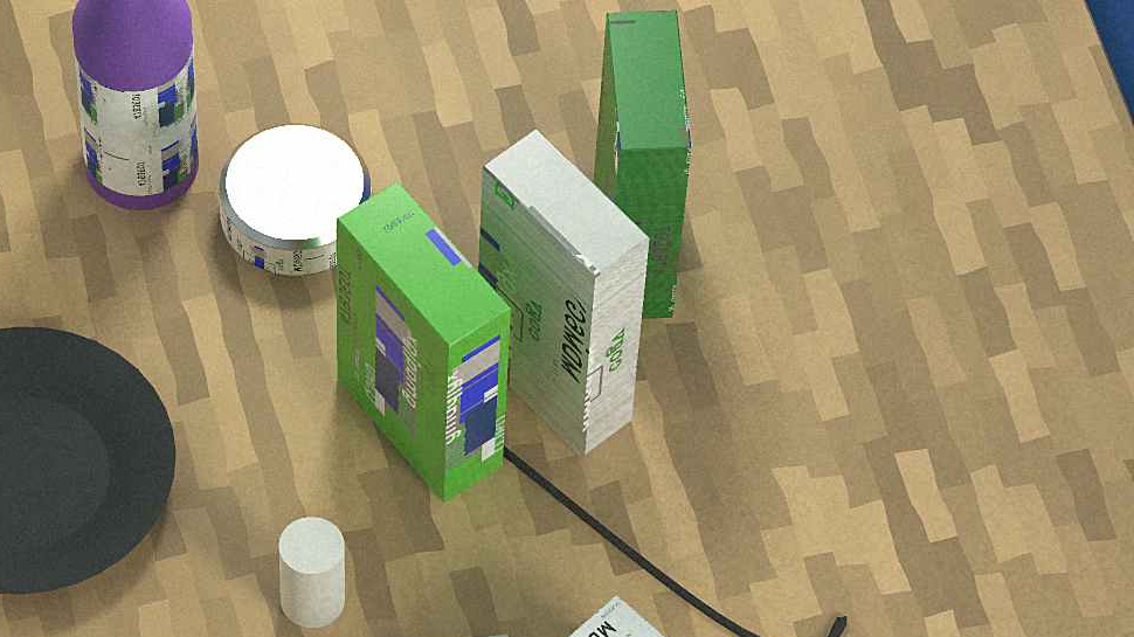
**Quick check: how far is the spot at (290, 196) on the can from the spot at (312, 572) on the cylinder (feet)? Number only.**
0.8

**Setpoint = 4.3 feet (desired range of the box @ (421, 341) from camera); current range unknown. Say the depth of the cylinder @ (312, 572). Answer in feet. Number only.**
8.2

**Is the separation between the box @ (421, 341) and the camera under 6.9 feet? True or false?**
false

